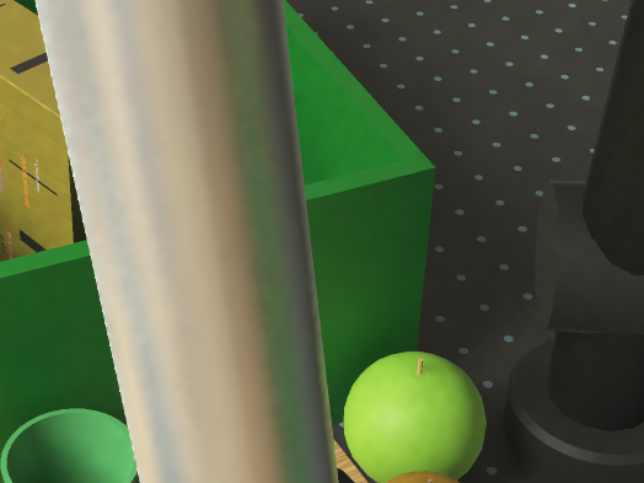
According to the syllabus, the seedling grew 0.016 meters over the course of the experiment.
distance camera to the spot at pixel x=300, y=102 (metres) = 0.96
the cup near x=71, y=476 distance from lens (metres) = 0.834
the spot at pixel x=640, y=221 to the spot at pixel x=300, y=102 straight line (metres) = 0.256
